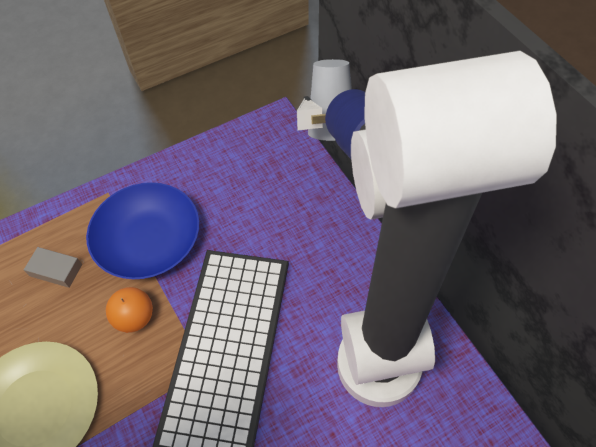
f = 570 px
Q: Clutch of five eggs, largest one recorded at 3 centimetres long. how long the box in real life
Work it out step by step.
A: Distance ≈ 87.4 cm
Edges: (29, 260), (76, 274)
Size in pixels = √((76 − 29)² + (274 − 260)²) = 49 px
True size = distance × size in pixels / focal length = 87.4 × 49 / 570 = 7.5 cm
